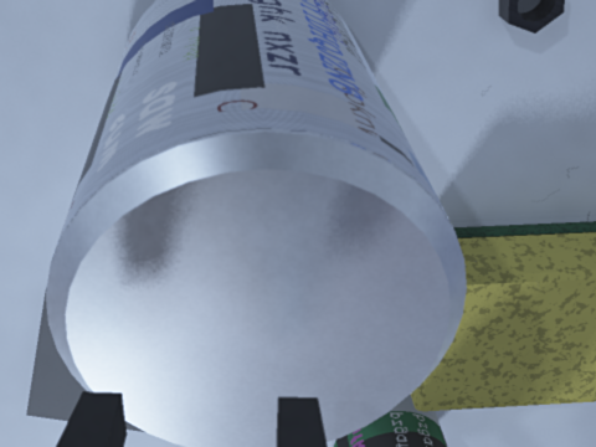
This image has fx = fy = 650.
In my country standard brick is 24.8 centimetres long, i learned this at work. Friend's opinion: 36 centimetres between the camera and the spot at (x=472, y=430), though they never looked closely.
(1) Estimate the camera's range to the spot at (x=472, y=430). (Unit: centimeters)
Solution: 31.1
